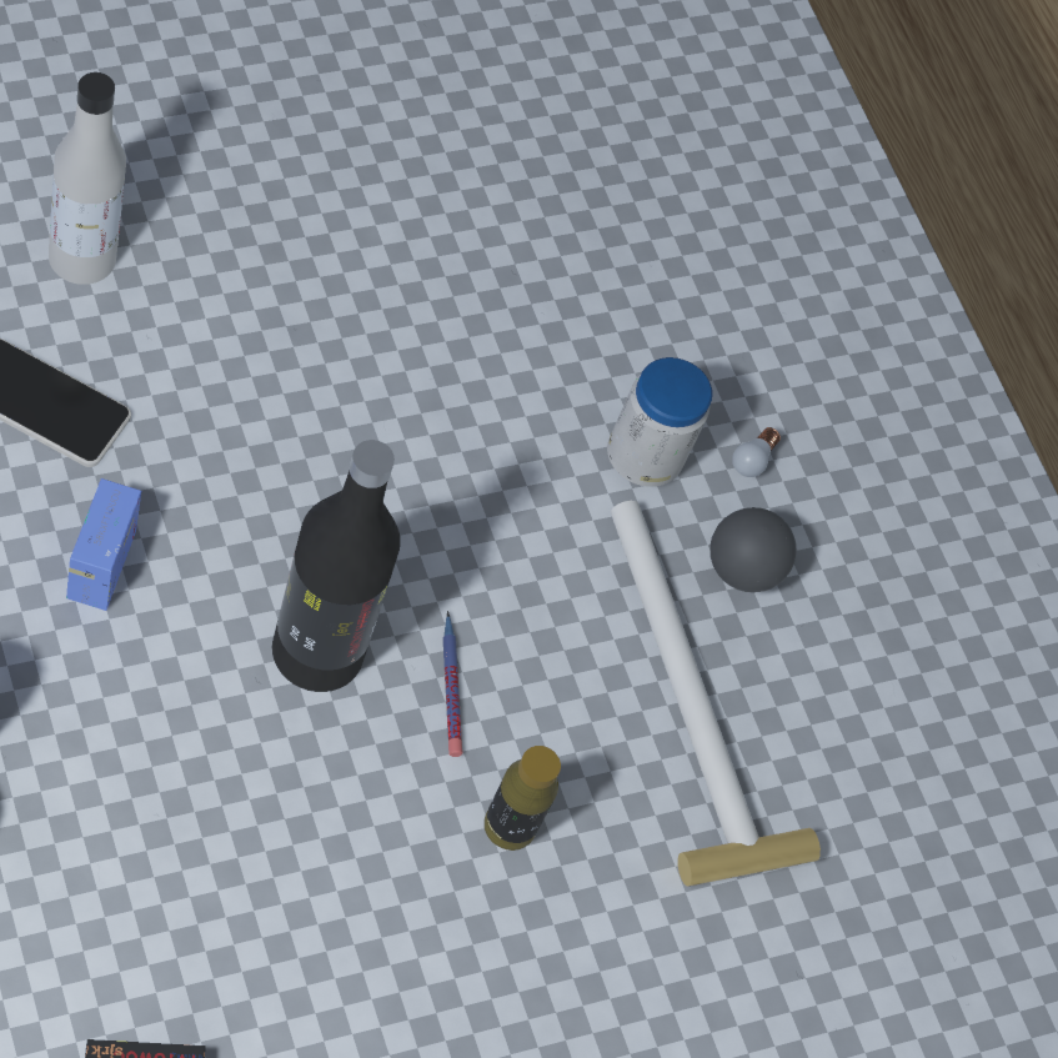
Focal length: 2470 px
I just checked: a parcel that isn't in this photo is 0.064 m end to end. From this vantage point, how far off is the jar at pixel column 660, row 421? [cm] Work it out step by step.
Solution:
Physical span ≈ 11.8 cm
Endpoints: (629, 481), (689, 362)
Apparent span = √((689 − 629)² + (481 − 362)²) = 133 px
Distance from the camera = focal length × physical span / apparent span = 2470 × 11.8 / 133 = 219.1 cm
